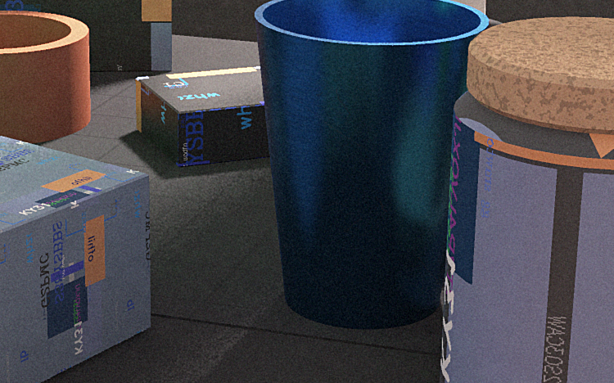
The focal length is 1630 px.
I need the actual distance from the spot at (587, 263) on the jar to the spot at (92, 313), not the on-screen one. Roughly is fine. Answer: About 9 inches.
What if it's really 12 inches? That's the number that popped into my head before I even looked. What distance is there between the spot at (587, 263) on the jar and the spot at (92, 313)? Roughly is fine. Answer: They're about 9 inches apart.
